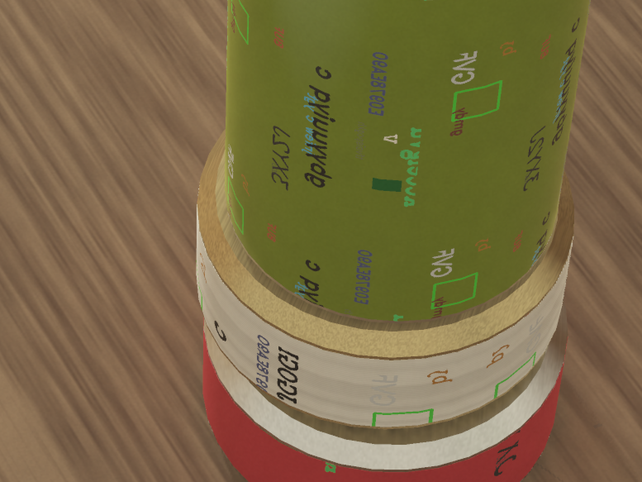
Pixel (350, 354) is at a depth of 63.6 cm.
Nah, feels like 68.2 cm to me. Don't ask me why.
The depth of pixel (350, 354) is 63.6 cm.
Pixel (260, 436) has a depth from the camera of 66.9 cm.
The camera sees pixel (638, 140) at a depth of 76.4 cm.
